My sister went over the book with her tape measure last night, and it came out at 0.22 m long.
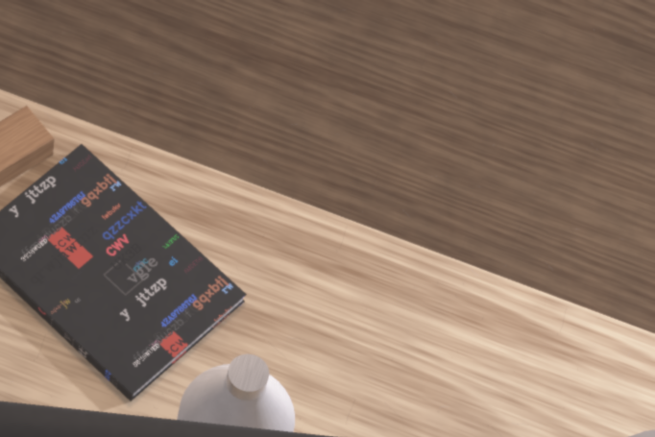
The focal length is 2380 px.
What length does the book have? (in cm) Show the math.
Actual span ≈ 22.0 cm, as given
There's nothing to calculate: the length is 22.0 cm.
